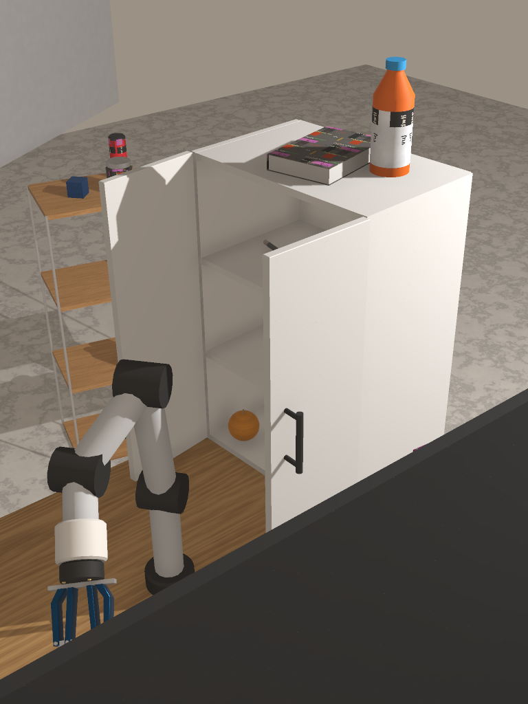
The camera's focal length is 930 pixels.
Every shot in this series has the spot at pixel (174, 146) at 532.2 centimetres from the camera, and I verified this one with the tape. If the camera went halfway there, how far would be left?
Going by the figure you gave, it's 266.1 centimetres.
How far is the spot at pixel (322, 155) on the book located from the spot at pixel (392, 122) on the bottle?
I get 10.7 centimetres.
